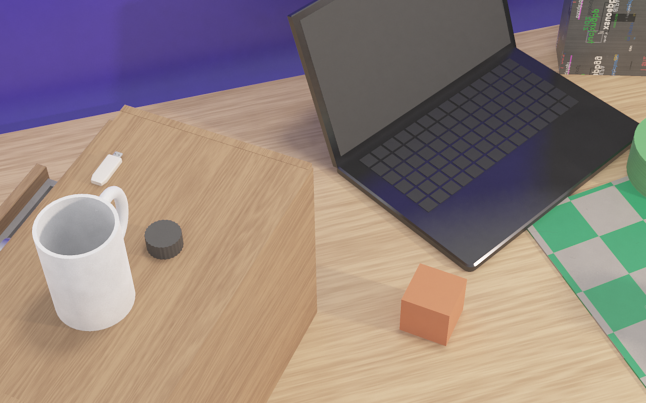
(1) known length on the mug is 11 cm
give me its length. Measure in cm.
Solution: 11
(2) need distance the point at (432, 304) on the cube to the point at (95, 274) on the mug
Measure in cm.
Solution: 39.1
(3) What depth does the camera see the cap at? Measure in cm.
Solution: 94.4
